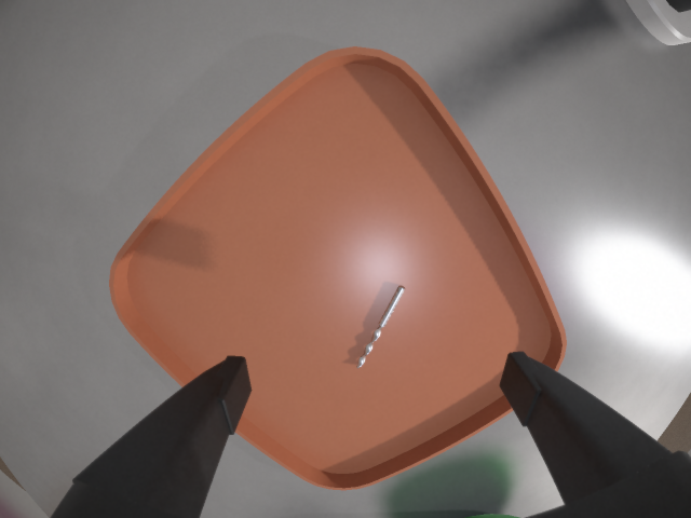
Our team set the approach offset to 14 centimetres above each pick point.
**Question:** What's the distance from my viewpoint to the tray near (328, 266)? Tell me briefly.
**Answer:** 14.6 centimetres from the camera.

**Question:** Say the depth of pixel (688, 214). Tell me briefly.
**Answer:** Estimated at 13.8 centimetres.

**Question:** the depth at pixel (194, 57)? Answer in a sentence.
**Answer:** It's roughly 11.7 centimetres from the lens.

